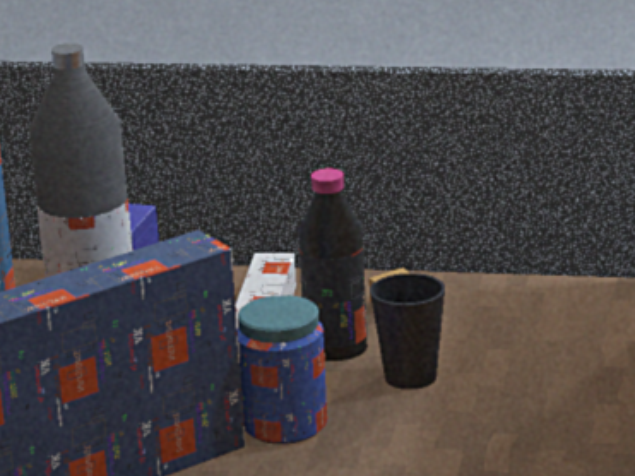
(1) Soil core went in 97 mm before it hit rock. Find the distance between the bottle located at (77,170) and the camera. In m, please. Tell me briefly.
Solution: Its depth is about 2.19 metres.
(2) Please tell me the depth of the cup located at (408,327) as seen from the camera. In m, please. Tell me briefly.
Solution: Somewhere near 2.15 metres.
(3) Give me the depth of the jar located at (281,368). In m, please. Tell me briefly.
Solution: Its depth is about 2.06 metres.
